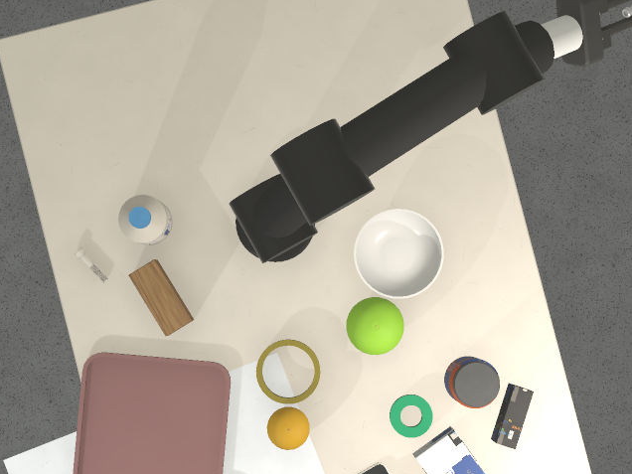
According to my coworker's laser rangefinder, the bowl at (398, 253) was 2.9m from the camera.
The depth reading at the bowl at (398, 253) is 2.9m.
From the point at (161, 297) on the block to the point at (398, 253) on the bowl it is 0.41m.
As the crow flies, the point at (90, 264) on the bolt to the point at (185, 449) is 0.35m.
